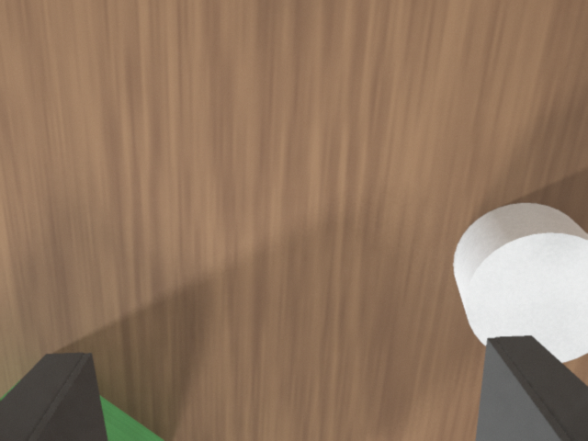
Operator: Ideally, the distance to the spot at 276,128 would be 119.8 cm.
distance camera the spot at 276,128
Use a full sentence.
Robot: The range from the camera to the spot at 276,128 is 12.4 cm.
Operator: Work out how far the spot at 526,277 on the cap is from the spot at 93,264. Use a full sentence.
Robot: The segment joining the spot at 526,277 on the cap and the spot at 93,264 has a length of 11.7 cm.
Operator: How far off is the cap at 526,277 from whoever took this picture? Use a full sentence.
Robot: Measured from the camera, the cap at 526,277 is 10.5 cm away.
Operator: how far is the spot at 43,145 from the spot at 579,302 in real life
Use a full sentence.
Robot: The segment joining the spot at 579,302 and the spot at 43,145 has a length of 13.9 cm.
